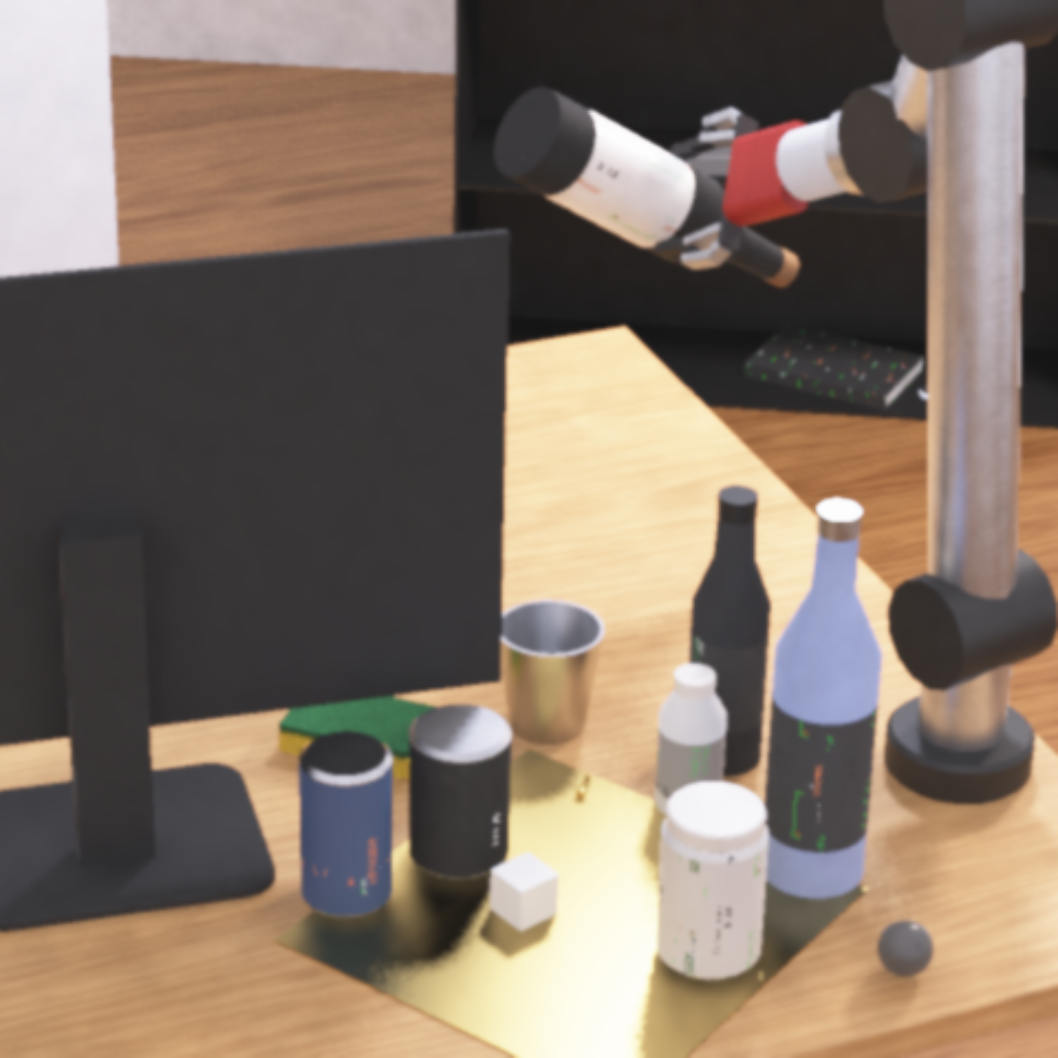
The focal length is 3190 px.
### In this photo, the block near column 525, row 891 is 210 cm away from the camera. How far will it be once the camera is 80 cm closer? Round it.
130 cm

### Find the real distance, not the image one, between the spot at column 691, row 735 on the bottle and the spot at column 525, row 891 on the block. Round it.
Approximately 18 cm

